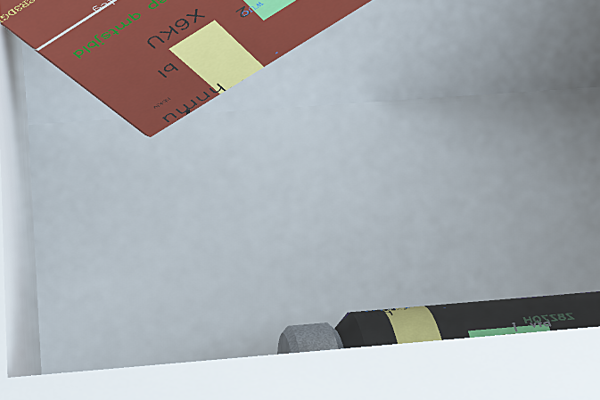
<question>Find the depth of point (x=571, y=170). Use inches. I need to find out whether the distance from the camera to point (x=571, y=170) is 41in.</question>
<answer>25.5in.</answer>
